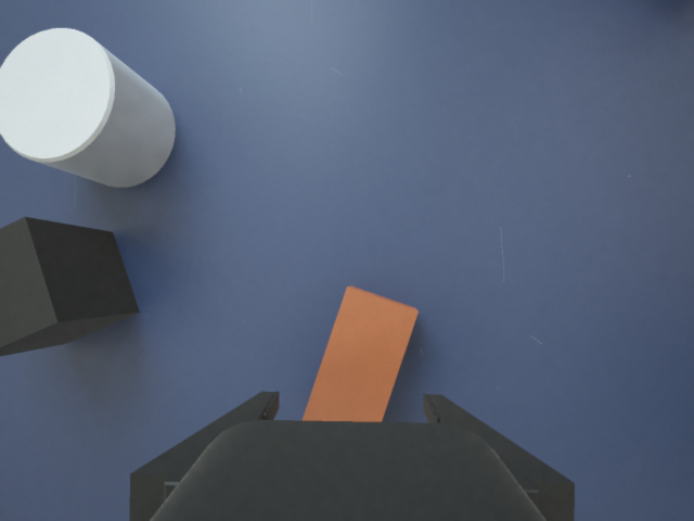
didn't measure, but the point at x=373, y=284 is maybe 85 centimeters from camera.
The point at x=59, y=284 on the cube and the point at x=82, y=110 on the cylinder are 8 centimeters apart.
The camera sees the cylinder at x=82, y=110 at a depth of 15 centimeters.
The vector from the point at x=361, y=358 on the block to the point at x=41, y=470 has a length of 19 centimeters.
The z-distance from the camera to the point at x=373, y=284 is 18 centimeters.
